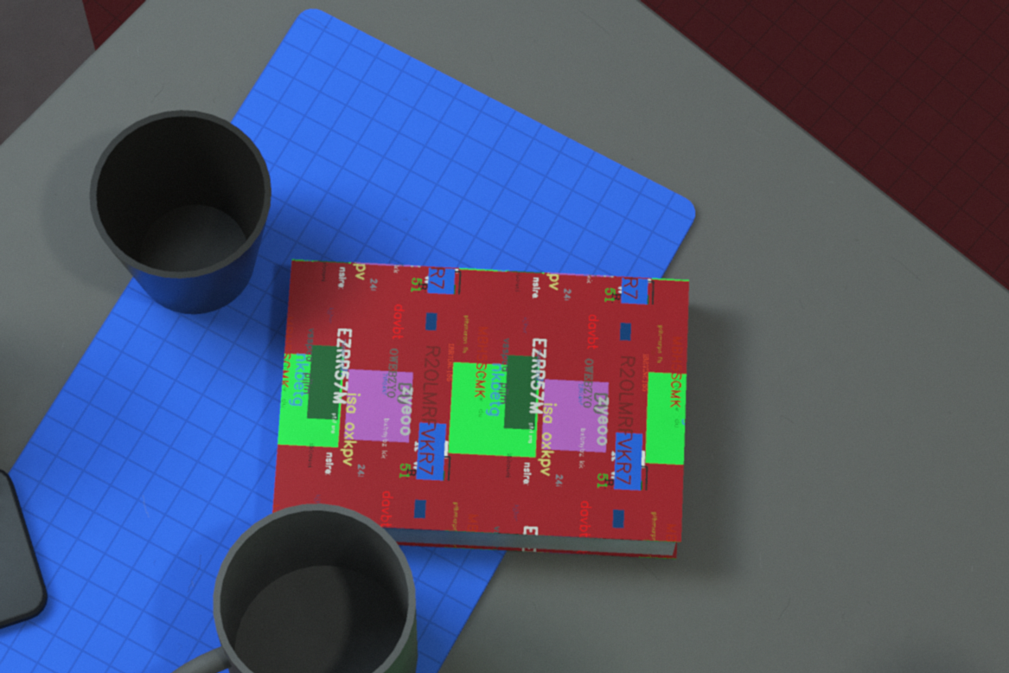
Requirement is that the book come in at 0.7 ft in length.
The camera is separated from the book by 4.6 ft.
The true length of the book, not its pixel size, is 0.6 ft.
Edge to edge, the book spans 0.4 ft.
